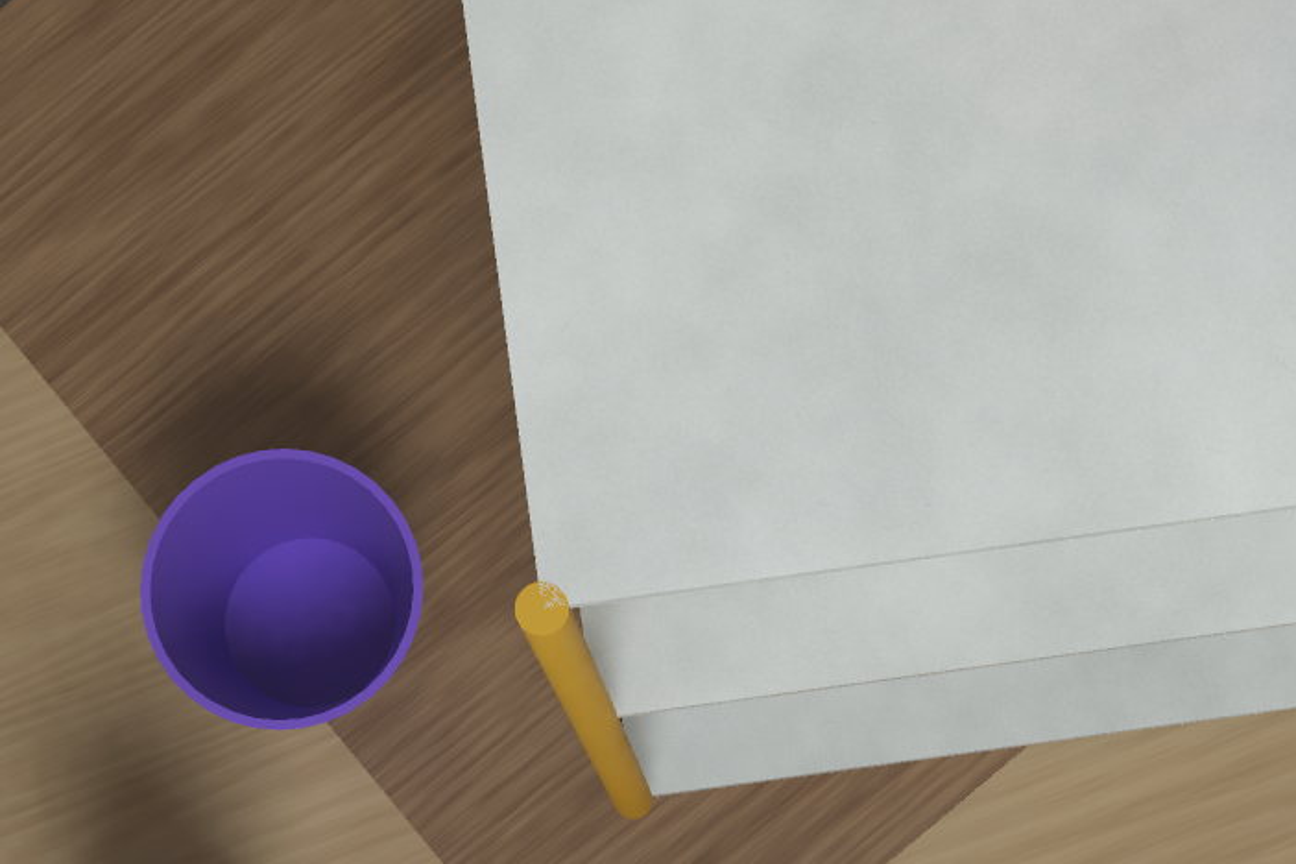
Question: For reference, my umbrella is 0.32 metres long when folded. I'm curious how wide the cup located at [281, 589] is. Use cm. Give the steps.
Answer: Distance ≈ 168.9 cm
Edges: (141, 588), (421, 588)
Size in pixels = 421 − 141 = 280 px
Focal length ≈ 5490 px
Physical size = distance × size in pixels ÷ focal length = 168.9 × 280 ÷ 5490 = 8.6 cm
